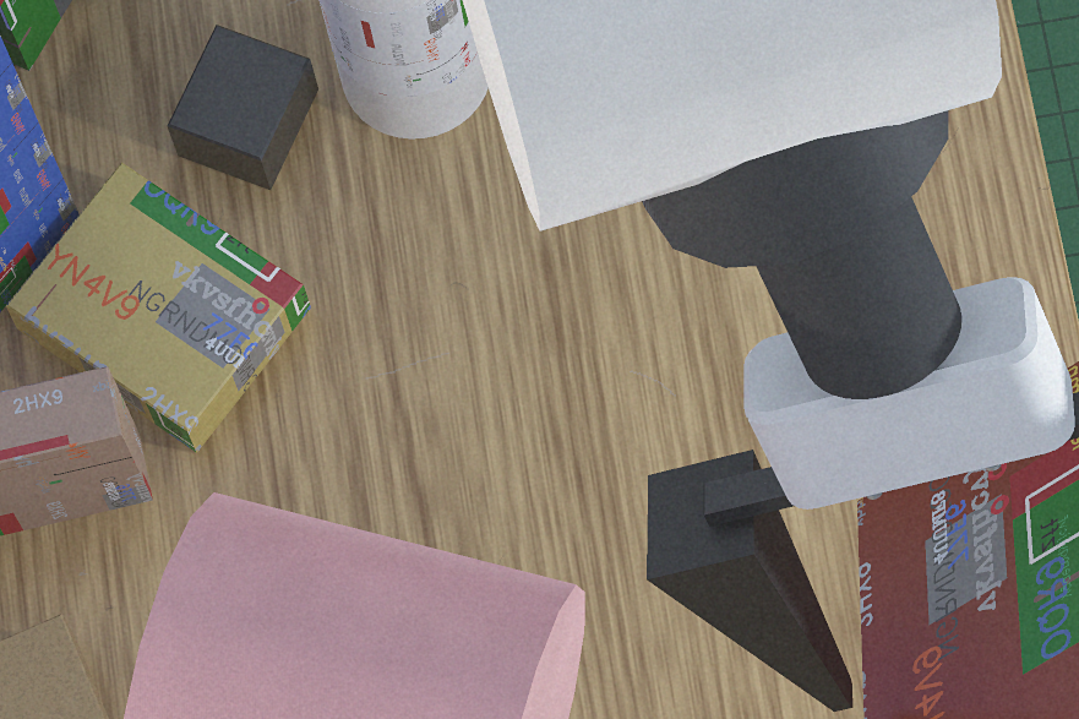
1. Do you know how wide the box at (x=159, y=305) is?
0.09 meters
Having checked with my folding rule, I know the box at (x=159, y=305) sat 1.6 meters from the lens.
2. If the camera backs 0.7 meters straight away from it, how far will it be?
2.3 meters
